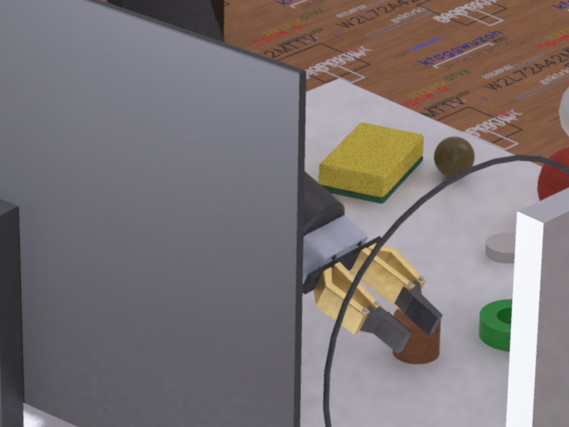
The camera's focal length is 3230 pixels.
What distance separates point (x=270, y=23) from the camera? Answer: 4.97 m
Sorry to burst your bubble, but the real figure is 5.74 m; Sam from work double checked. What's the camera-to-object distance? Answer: 5.74 m
